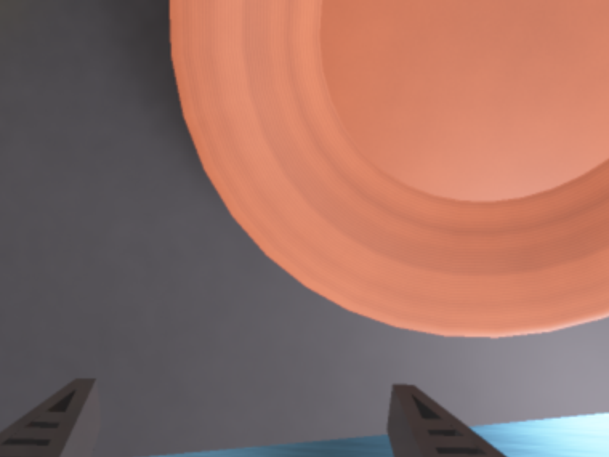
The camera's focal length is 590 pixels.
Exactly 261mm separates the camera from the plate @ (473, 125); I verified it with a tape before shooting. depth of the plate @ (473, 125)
261mm
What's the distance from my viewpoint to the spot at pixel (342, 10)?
approximately 238mm
